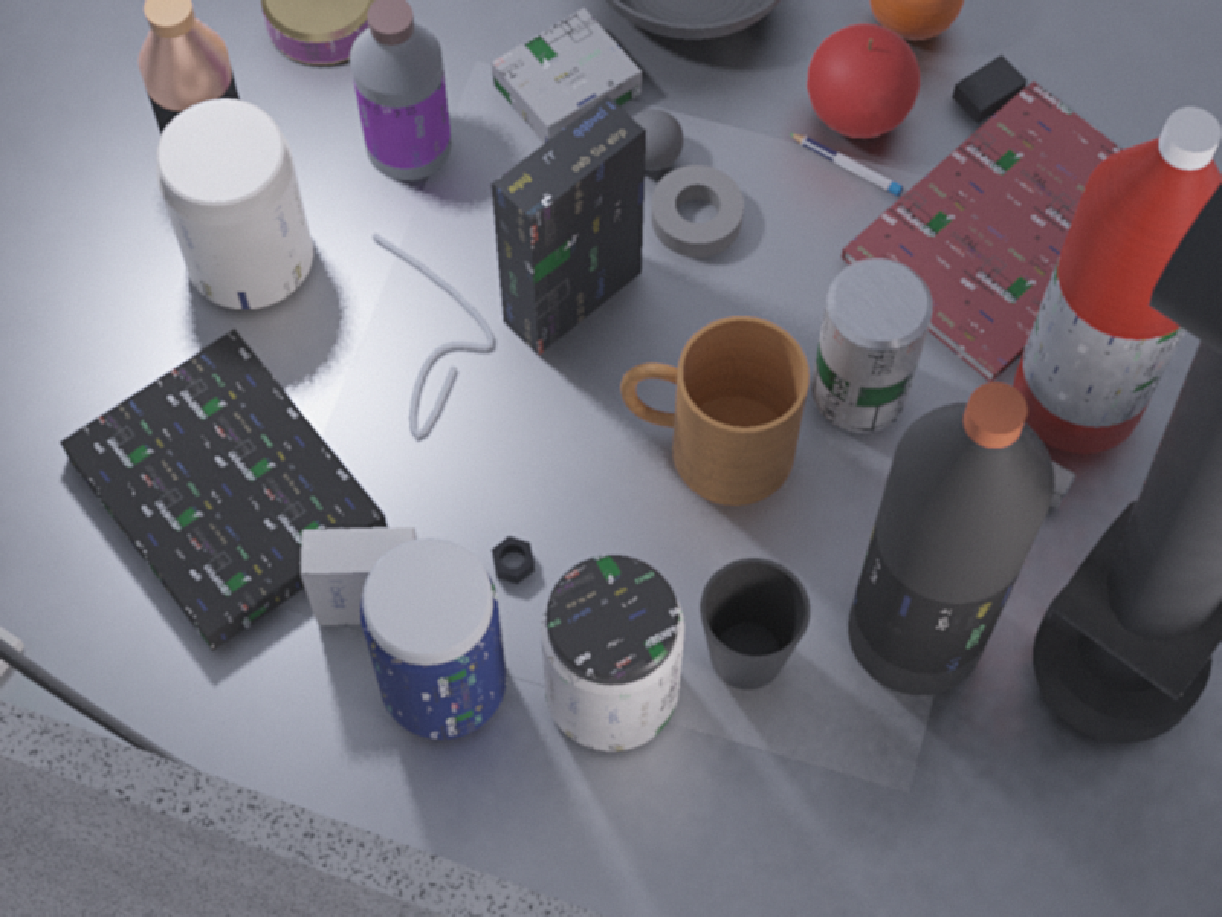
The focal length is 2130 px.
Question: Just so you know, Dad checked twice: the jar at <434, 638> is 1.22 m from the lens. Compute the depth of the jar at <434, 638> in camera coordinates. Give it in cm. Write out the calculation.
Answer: Depth = 122.0 cm (given)
There's nothing to calculate: the depth is 122.0 cm.
